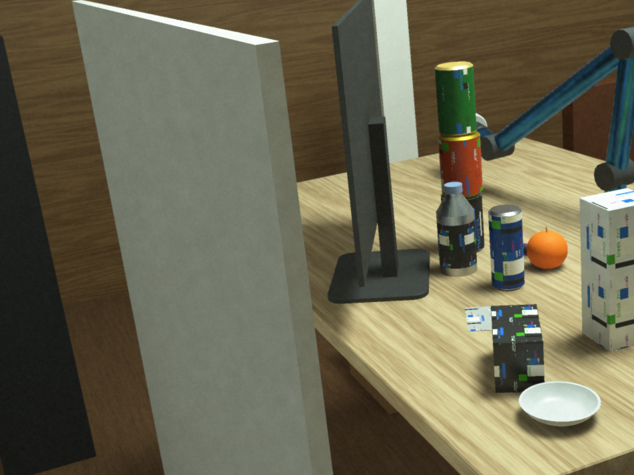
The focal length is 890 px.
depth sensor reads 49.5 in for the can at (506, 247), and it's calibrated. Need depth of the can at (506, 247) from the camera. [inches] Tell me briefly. Depth: 49.5 in.
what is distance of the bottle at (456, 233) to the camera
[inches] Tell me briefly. Depth: 52.5 in.
